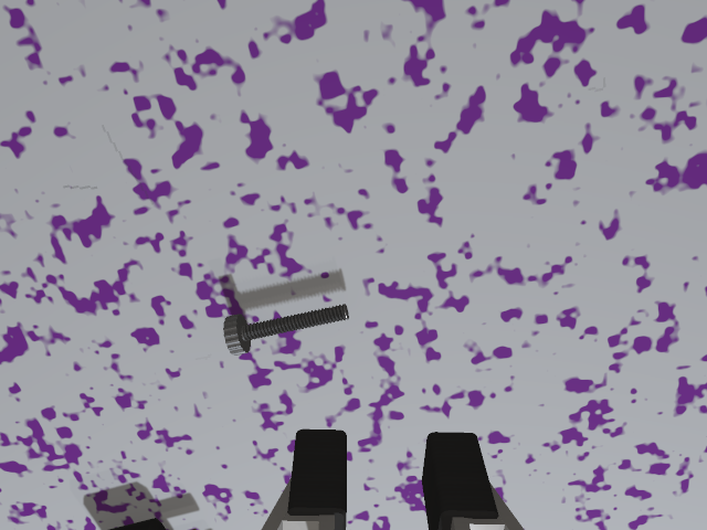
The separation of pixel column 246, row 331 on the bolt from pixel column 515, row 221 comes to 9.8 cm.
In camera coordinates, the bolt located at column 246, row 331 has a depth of 20.3 cm.
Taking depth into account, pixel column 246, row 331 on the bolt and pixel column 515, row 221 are 9.8 cm apart.
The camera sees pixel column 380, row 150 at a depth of 18.5 cm.
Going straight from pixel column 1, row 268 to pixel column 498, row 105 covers 17.6 cm.
